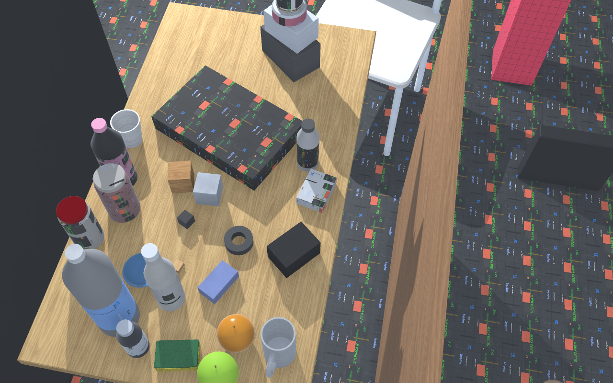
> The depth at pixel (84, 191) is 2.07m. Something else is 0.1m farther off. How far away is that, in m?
It works out to 2.17m.
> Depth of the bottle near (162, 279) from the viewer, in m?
The camera is 1.24m from the bottle near (162, 279).
